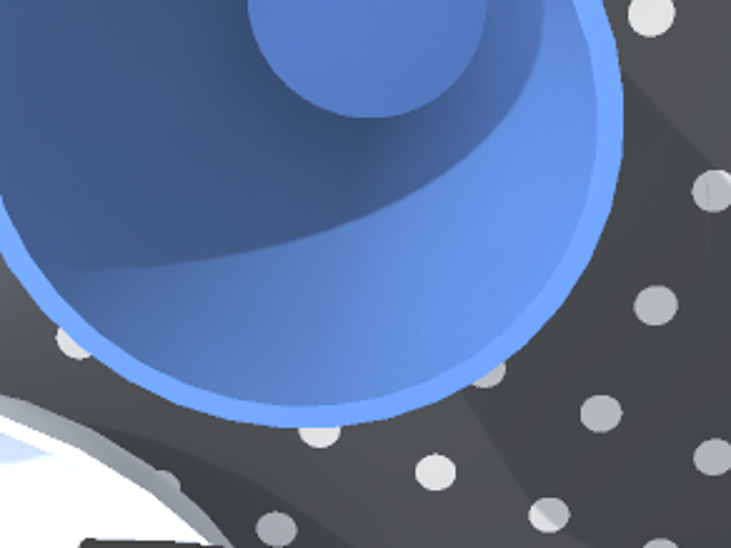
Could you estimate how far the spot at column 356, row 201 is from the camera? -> Maybe 20.4 cm.
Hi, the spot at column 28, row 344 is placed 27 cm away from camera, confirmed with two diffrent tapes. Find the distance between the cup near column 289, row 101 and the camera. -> The depth is 23.5 cm.
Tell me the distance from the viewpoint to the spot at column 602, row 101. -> 13.1 cm from the camera.
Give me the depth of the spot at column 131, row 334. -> The camera is 15.1 cm from the spot at column 131, row 334.
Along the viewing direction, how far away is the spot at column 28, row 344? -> Depth: 27 cm.
